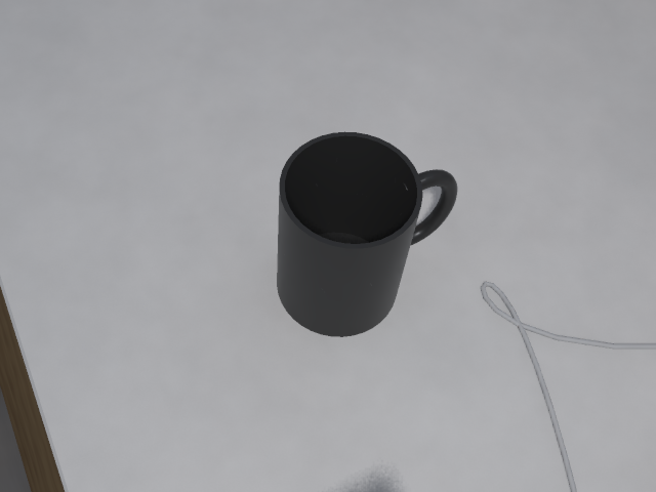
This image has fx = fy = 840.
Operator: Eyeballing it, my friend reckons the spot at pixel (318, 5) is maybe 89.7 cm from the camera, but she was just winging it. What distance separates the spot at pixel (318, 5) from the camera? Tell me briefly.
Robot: Maybe 68.7 cm.
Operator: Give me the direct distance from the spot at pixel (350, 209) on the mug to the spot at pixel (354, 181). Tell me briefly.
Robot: That's roughly 3 cm.
